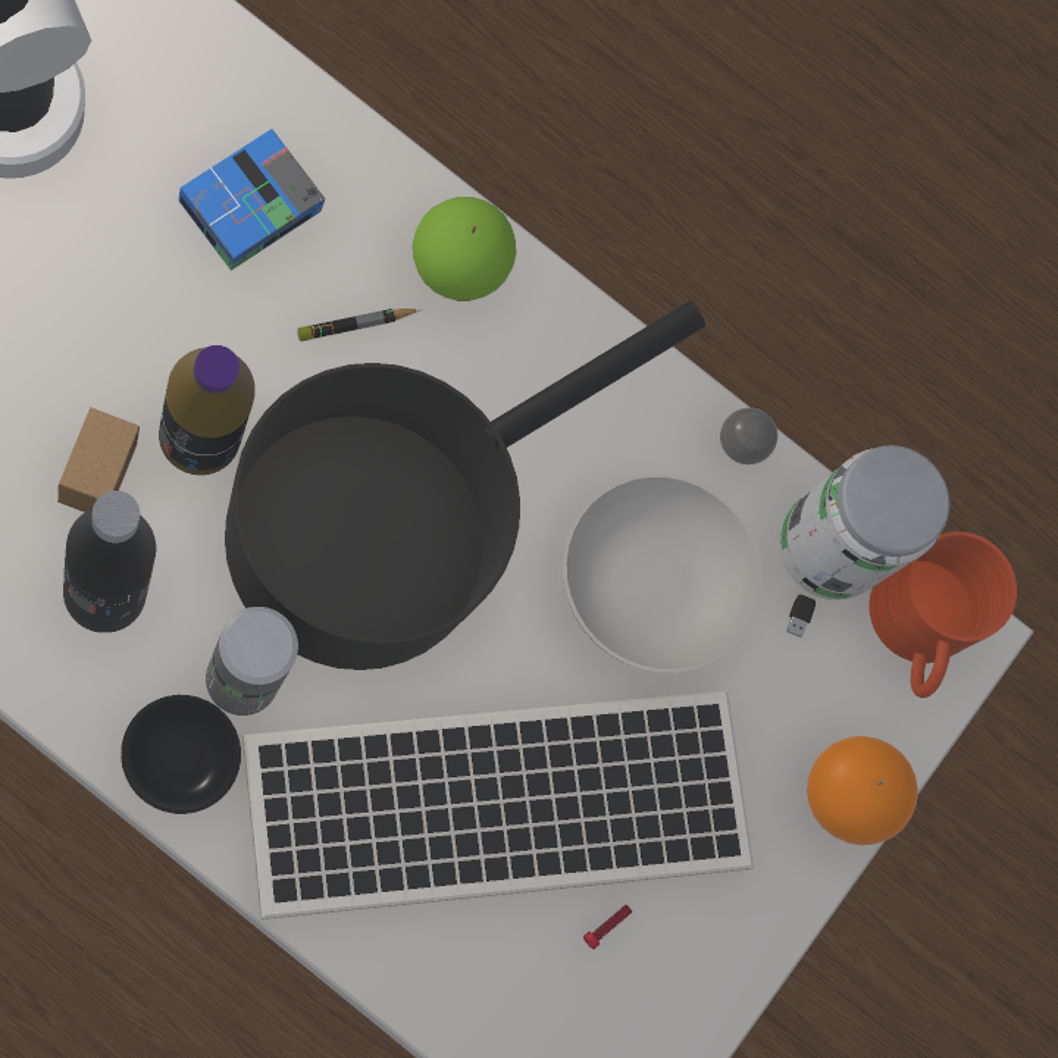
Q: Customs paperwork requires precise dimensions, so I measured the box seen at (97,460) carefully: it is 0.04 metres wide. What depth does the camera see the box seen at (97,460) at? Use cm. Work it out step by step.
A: Actual span ≈ 4.0 cm (from the question)
Edges: (71, 453), (124, 474)
Apparent span = √((124 − 71)² + (474 − 453)²) = 57 px
Focal length ≈ 2400 px
Depth = focal length × actual span / apparent span = 2400 × 4.0 / 57 = 168.4 cm
